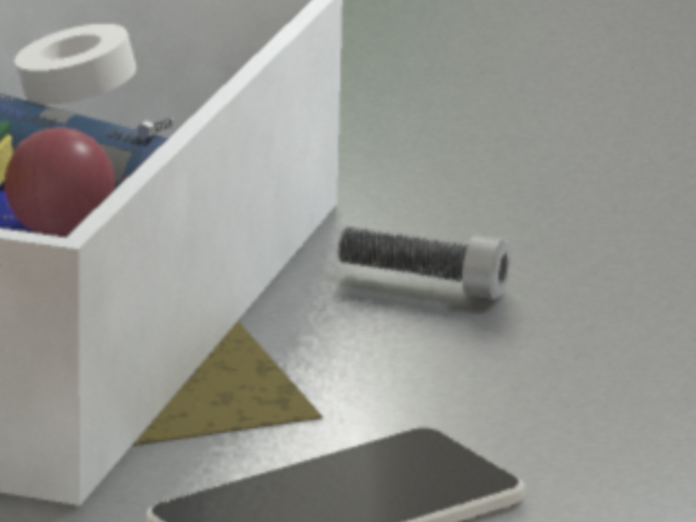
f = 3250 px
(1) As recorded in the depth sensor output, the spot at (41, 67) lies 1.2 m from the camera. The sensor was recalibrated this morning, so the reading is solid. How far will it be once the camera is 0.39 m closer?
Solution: That comes to 0.81 m.
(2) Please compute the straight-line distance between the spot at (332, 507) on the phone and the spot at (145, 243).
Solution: 0.11 m
